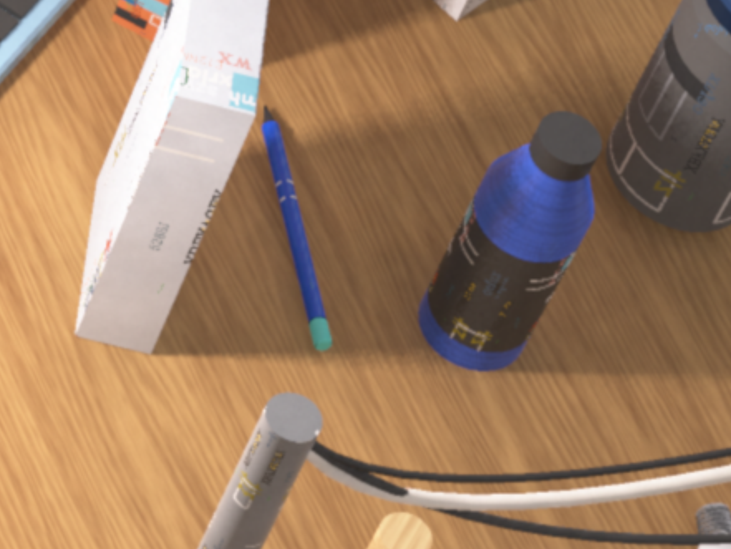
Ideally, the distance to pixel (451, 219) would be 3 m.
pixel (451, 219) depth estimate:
2.22 m
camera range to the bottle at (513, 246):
2.1 m
